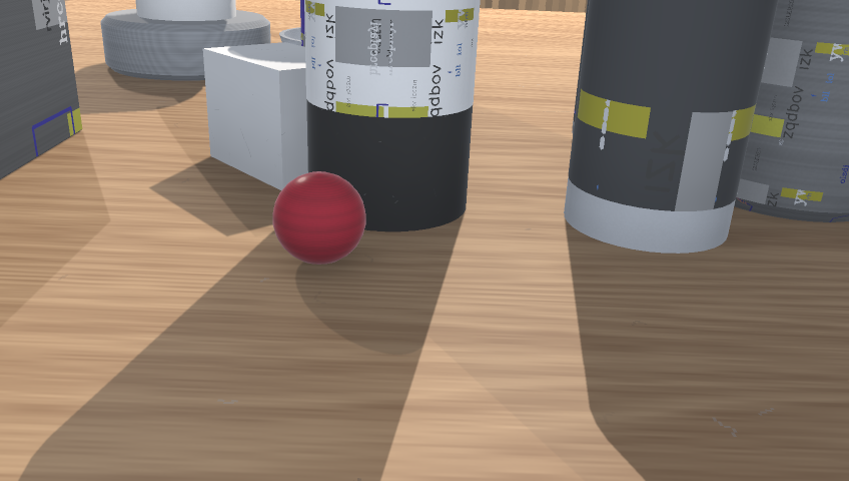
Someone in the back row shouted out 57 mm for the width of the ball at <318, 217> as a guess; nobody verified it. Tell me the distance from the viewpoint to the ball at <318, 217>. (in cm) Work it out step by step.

Actual span ≈ 2.7 cm
Edge pixels: (272, 217), (364, 217)
Apparent span = 364 - 272 = 92 px
Focal length ≈ 740 px
Distance from the camera = focal length · actual span / apparent span = 740 · 2.7 / 92 = 21.7 cm
